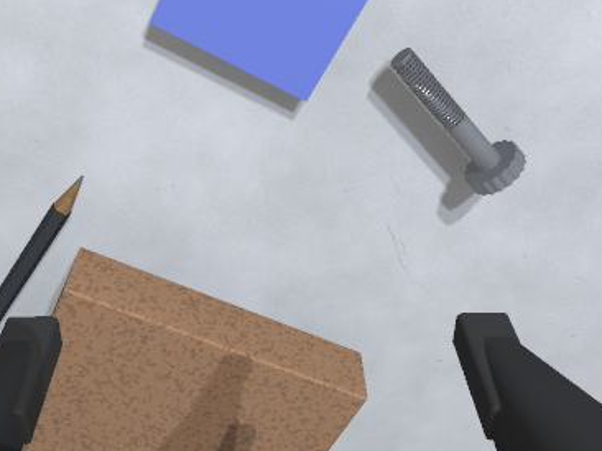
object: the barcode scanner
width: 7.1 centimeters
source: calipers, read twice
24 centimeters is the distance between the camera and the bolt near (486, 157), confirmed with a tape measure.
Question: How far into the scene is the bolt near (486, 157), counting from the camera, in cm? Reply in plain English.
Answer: The distance between the lens and the bolt near (486, 157) is 24 centimeters.

